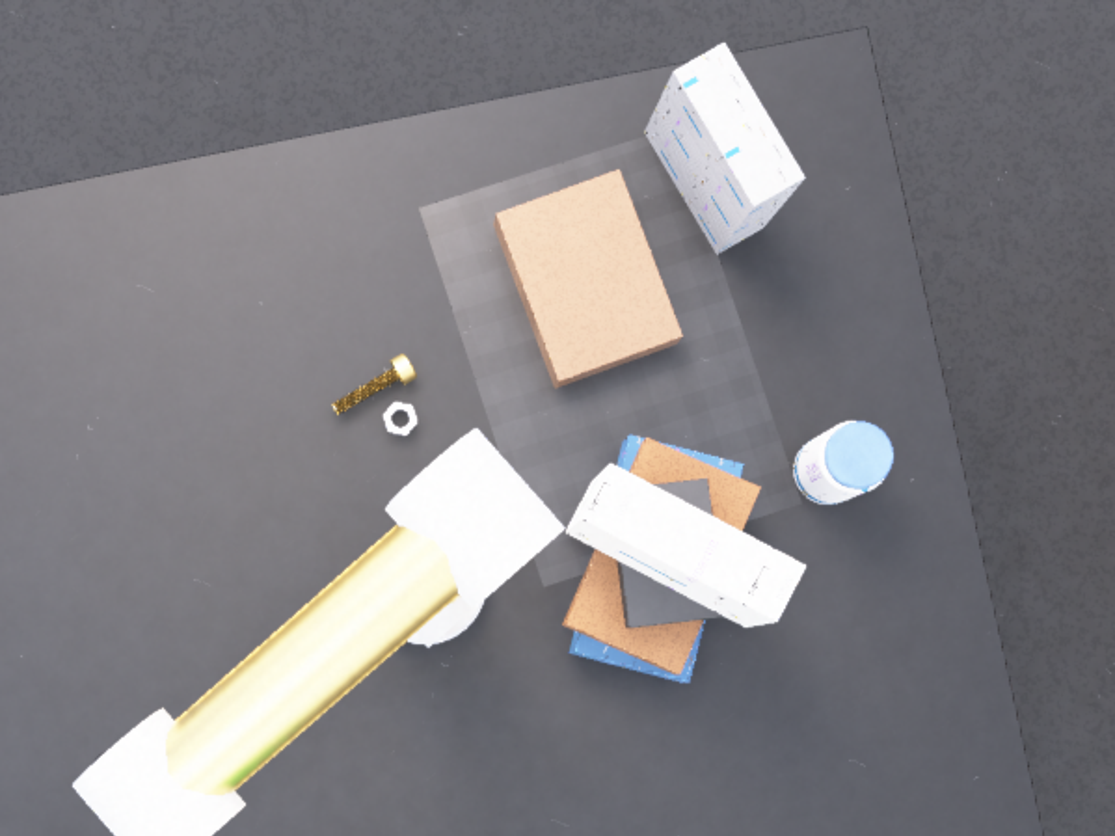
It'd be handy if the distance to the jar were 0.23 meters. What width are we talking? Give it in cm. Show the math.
Distance from the camera ≈ 199.1 cm
Opposite edges: (828, 432), (859, 494)
Size in pixels = √((859 − 828)² + (494 − 432)²) = 69 px
Focal length ≈ 2010 px
Actual size = distance from the camera × size in pixels ÷ focal length = 199.1 × 69 ÷ 2010 = 6.8 cm
